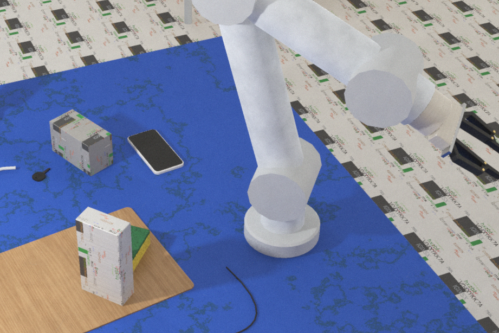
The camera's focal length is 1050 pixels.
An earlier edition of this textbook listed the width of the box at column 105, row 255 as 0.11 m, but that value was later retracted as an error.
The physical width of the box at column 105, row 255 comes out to 0.1 m.
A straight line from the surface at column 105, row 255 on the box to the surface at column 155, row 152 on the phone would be 0.44 m long.
